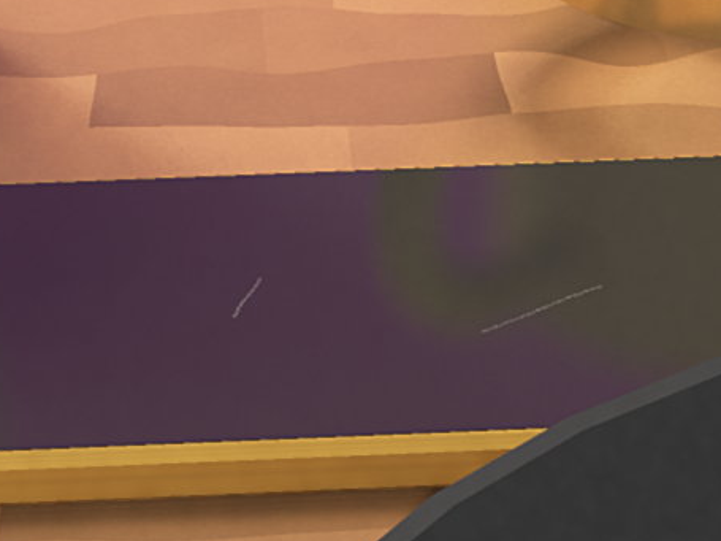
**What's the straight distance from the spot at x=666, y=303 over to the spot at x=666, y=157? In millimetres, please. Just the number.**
38

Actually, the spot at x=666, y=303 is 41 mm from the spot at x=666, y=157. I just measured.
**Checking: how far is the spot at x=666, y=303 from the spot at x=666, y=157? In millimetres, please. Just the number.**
41

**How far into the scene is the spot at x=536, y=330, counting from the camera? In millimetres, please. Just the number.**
589

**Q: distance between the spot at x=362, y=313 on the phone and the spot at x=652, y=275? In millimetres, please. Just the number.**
42

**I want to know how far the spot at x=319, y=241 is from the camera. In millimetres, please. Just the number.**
611

